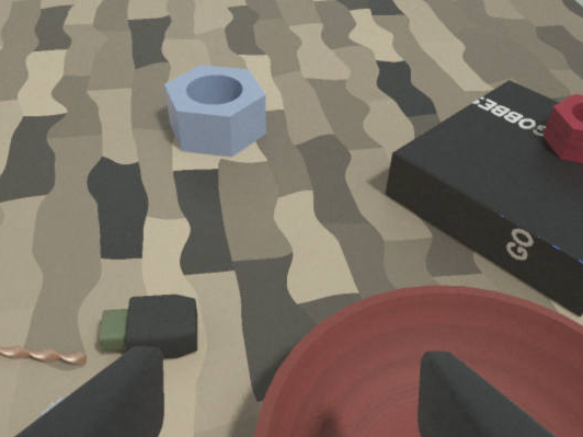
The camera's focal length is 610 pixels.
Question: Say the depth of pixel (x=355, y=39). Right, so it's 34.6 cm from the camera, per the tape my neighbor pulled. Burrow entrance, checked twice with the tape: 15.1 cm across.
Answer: Pixel (x=355, y=39) sits 34.6 cm from the camera.

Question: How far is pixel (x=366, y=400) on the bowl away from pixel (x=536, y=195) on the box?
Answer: Measured point to point, pixel (x=366, y=400) on the bowl and pixel (x=536, y=195) on the box are 9.8 cm apart.

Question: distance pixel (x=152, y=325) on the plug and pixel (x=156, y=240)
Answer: The straight-line distance between pixel (x=152, y=325) on the plug and pixel (x=156, y=240) is 5.1 cm.

